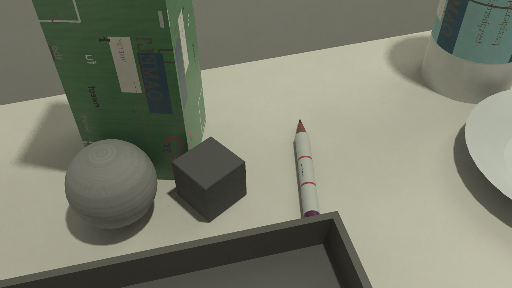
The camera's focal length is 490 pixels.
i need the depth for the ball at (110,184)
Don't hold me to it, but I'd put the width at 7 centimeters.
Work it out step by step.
Real size ≈ 5.5 cm
Opposite edges: (66, 172), (155, 195)
Size in the image = √((155 - 66)² + (195 - 172)²) = 92 px
Distance = focal length × real size / size in the image = 490 × 5.5 / 92 = 29.3 cm
